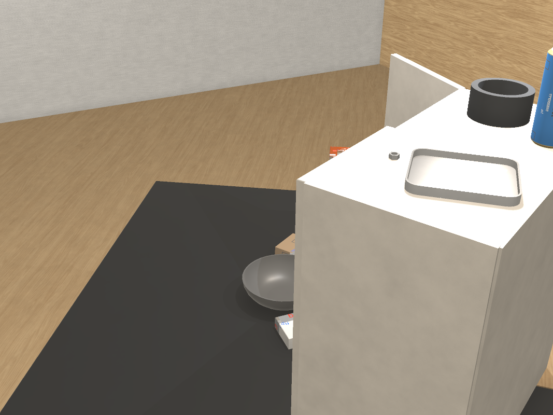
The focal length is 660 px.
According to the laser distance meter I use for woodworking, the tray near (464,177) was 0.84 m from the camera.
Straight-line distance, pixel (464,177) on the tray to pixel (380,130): 0.18 m.
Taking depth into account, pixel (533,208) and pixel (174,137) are 3.41 m apart.
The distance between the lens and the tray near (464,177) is 0.84 m.
